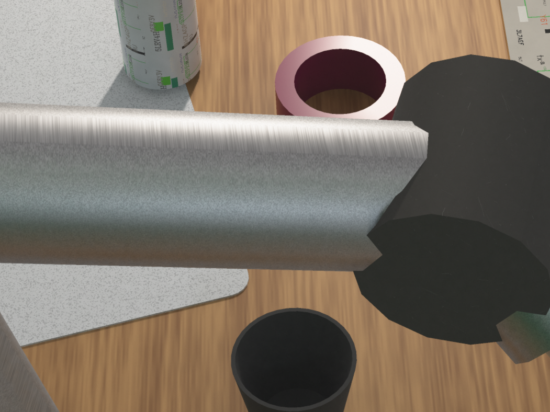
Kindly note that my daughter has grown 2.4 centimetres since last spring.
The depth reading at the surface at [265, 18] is 147 centimetres.
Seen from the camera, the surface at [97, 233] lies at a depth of 68 centimetres.
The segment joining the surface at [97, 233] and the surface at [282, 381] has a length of 53 centimetres.
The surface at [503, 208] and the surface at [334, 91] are 73 centimetres apart.
